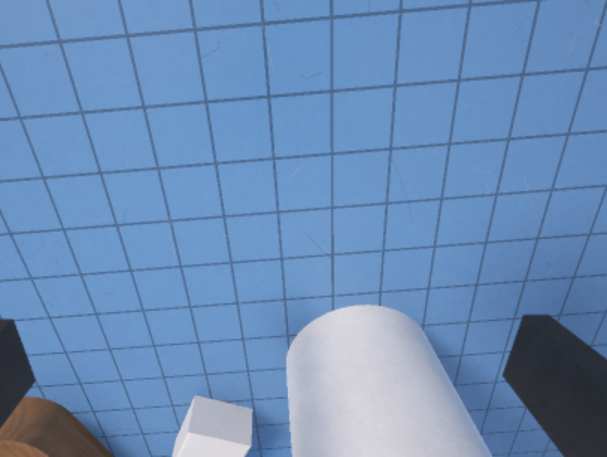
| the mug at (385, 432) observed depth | 11.8 cm |
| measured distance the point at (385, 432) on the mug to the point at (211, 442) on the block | 9.8 cm |
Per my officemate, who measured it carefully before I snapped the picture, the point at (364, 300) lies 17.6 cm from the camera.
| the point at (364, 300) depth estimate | 17.6 cm |
